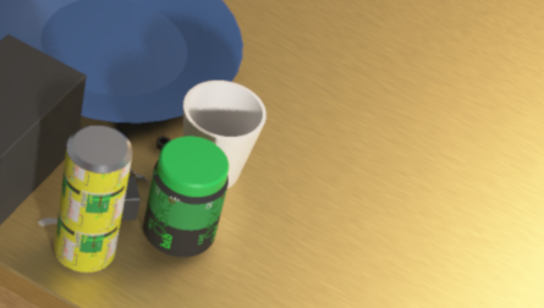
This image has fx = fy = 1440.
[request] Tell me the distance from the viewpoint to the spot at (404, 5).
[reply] 157.8 cm
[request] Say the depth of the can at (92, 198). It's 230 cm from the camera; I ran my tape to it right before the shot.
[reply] 230 cm
